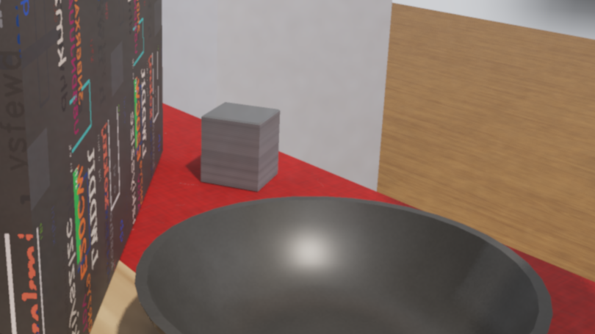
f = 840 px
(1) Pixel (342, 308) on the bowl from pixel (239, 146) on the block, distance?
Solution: 111 millimeters.
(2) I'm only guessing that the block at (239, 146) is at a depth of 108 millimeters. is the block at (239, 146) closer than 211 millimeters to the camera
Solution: No.
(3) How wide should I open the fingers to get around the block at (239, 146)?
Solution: 32 millimeters.
